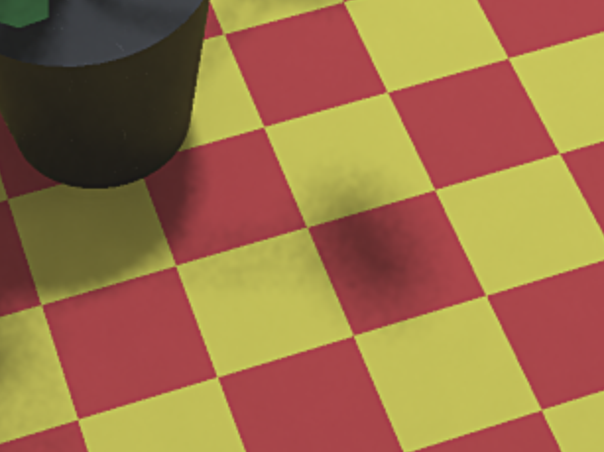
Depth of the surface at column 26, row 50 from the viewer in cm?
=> 64.4 cm
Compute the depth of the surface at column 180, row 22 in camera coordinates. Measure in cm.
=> 64.9 cm
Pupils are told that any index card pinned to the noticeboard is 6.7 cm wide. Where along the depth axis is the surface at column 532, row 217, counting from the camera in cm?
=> 70.2 cm
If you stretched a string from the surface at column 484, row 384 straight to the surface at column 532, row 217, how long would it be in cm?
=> 6.9 cm
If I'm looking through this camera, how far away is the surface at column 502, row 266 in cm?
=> 69 cm
